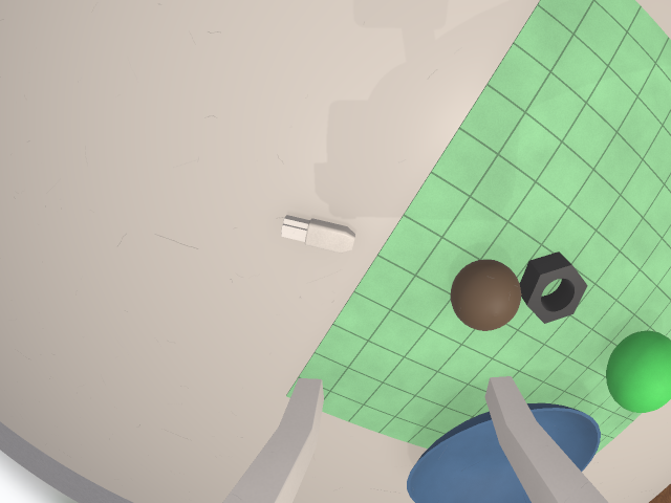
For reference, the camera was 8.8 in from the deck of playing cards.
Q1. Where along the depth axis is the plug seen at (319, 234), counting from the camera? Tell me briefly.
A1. Depth: 8.3 in.

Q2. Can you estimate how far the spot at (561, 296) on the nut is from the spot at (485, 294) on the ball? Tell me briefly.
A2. Close to 3 in.

